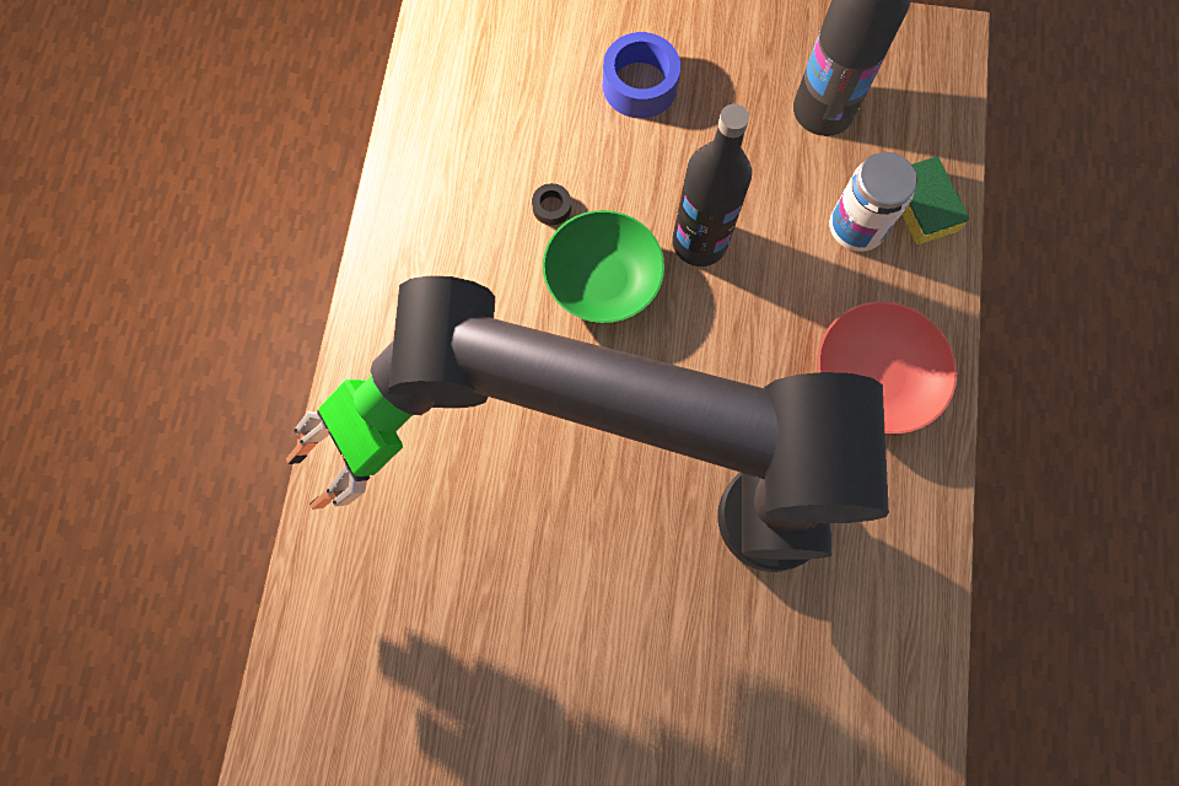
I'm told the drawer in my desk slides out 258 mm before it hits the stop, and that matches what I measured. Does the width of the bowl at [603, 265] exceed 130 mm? Yes
